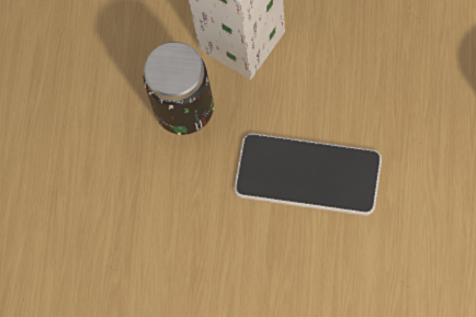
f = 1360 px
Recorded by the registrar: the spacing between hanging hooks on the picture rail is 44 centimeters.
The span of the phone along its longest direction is 15 centimeters.
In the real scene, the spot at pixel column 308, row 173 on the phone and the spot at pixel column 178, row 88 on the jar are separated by 18 centimeters, point to point.
